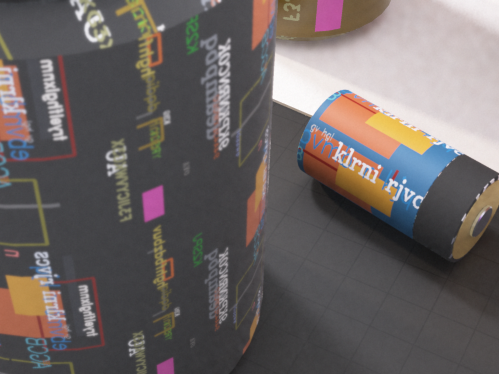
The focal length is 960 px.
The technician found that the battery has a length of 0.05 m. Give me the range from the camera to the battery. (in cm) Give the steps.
Real size: about 5.0 cm (your figure)
Endpoints: (309, 121), (488, 225)
Apparent size = sqrt((488 - 309)^2 + (225 - 121)^2) = 207 px
Depth = focal length * real size / apparent size = 960 * 5.0 / 207 = 23.2 cm
